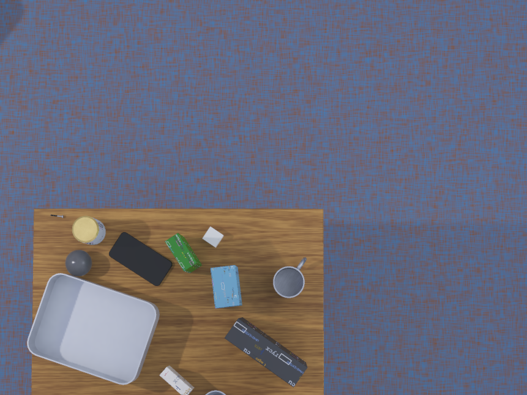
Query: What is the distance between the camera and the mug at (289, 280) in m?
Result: 3.21
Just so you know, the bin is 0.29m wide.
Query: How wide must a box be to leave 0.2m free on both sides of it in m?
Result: 0.69
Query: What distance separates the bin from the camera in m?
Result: 3.2
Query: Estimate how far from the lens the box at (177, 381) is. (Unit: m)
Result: 3.12
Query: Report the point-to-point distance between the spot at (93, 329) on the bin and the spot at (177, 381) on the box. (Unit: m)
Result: 0.26
